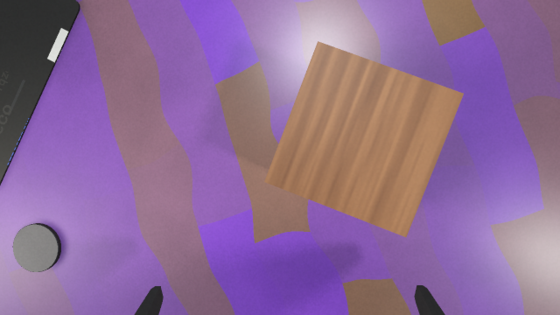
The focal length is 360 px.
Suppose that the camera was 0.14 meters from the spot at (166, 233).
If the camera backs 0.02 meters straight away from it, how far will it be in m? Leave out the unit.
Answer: 0.16
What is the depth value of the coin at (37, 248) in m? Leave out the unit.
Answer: 0.142
